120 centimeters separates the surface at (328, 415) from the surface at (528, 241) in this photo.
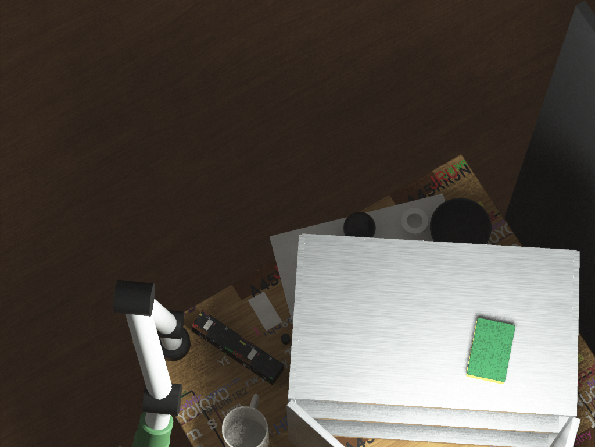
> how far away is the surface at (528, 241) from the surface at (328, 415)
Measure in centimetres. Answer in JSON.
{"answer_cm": 120}
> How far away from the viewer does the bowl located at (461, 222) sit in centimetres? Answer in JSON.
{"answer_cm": 370}
